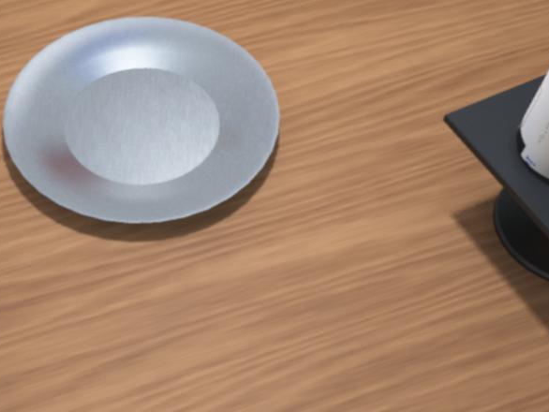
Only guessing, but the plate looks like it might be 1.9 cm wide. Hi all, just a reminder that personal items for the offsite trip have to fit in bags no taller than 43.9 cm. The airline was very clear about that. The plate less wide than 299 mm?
yes
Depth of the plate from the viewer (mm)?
727 mm
